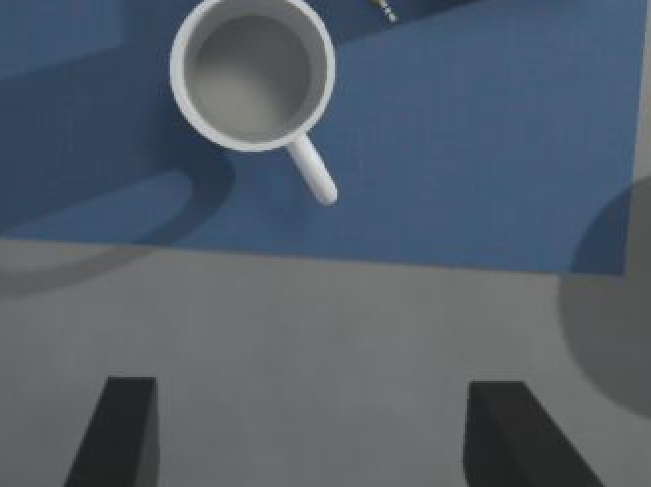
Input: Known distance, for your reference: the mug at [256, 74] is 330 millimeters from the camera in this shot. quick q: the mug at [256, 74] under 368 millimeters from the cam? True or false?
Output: true
